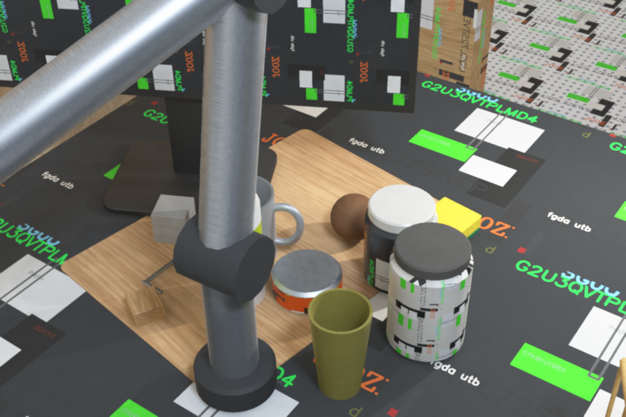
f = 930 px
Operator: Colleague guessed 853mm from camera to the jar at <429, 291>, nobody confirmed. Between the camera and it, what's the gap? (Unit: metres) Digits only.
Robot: 0.965
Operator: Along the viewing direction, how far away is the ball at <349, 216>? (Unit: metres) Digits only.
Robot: 1.161
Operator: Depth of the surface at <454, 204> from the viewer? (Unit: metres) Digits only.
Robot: 1.215
